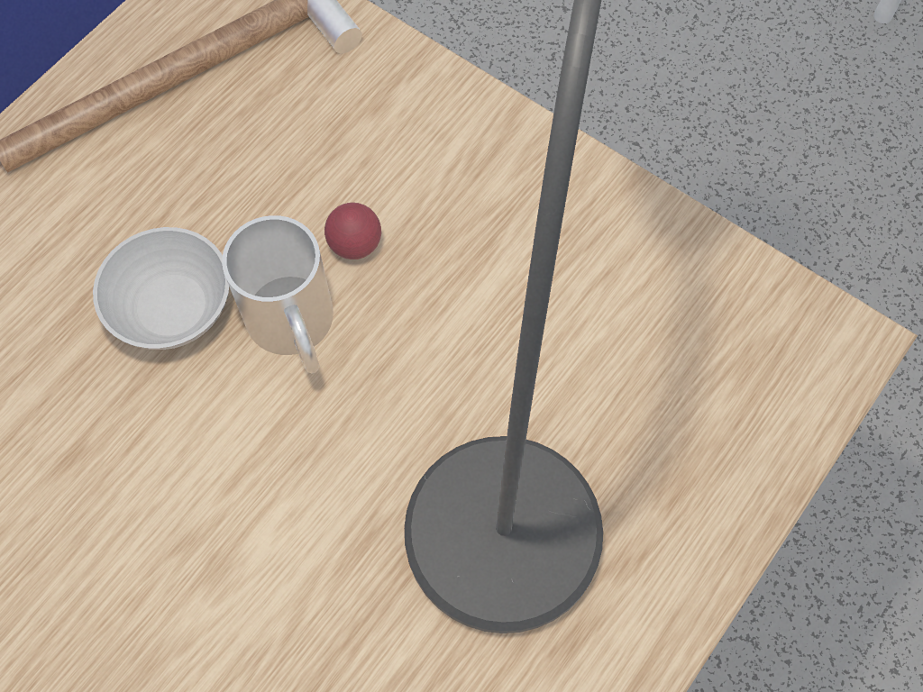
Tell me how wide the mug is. about 63 mm
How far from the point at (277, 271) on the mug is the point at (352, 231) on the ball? about 66 mm
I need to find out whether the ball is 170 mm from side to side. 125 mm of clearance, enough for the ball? yep
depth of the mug about 849 mm
